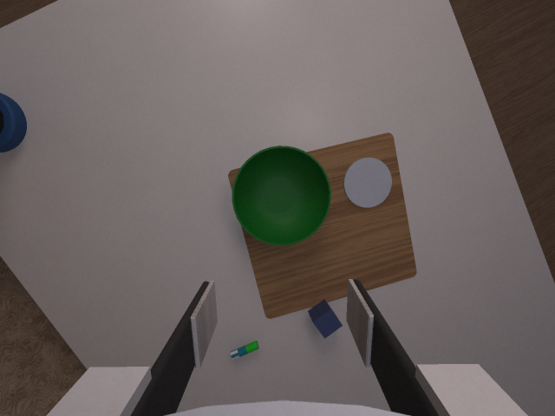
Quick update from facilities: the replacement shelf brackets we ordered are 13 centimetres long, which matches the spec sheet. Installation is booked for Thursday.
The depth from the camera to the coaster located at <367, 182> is 43 centimetres.
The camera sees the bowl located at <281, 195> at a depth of 42 centimetres.
